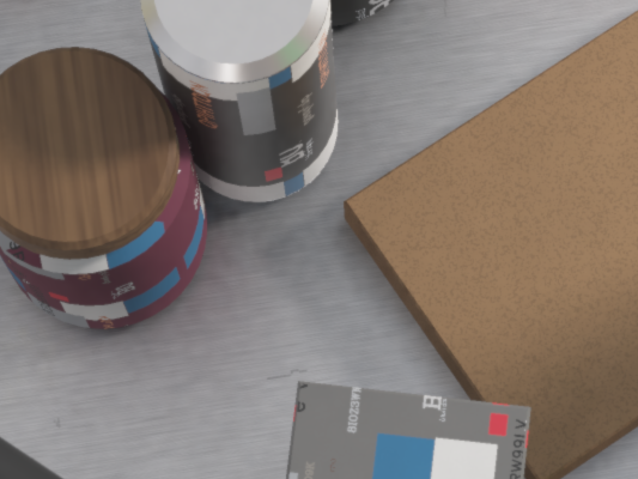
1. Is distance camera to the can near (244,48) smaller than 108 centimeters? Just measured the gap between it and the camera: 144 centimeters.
No.
